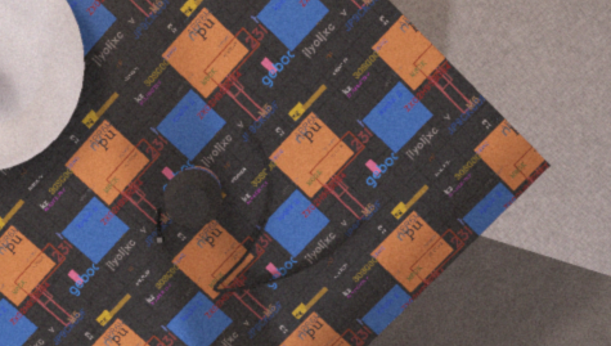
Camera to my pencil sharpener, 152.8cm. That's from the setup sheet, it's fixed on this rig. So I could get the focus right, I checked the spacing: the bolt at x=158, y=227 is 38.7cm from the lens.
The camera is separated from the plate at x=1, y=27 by 35.9cm.
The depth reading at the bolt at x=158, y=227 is 38.7cm.
